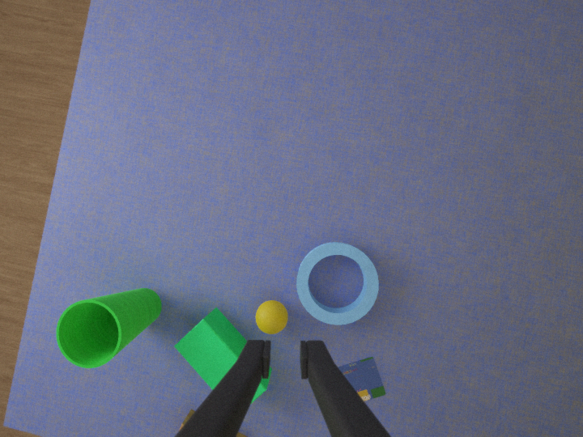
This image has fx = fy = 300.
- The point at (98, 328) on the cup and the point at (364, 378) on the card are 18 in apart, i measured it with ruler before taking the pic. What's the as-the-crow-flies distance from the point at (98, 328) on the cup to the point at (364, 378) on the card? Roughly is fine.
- 18 in, as you mentioned.
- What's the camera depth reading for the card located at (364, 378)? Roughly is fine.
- 21 in from the camera.
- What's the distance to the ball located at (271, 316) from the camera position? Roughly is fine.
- Depth: 19 in.
